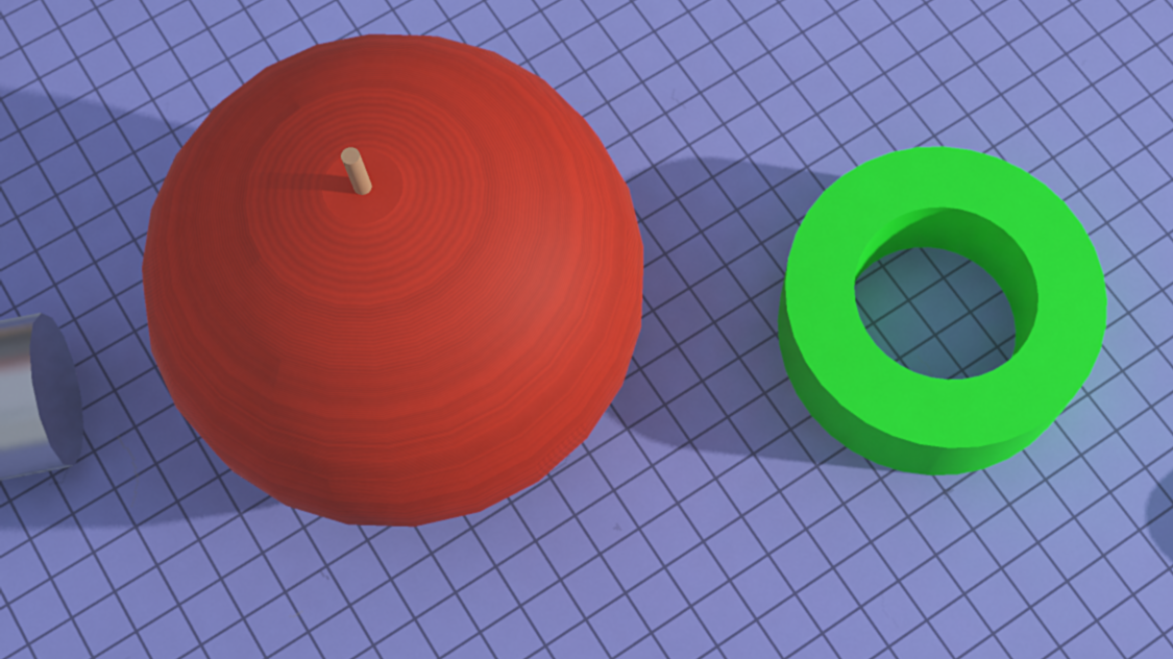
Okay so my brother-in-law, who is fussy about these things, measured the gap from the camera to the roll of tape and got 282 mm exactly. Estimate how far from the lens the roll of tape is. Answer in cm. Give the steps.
Distance from the camera = 28.2 cm (from the question)
No estimate is needed, so the answer is 28.2 cm.
